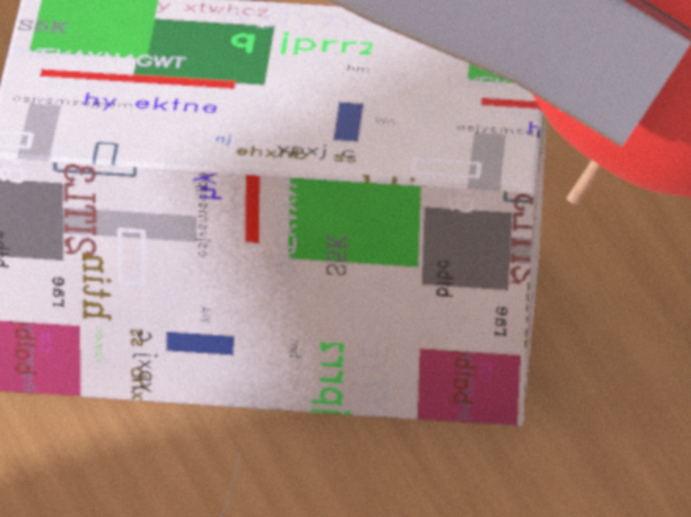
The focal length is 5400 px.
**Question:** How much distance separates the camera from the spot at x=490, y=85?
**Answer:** 1227mm

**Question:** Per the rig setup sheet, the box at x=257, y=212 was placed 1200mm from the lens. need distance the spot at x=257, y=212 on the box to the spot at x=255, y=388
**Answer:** 49mm

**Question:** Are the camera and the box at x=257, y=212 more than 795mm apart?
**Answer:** yes

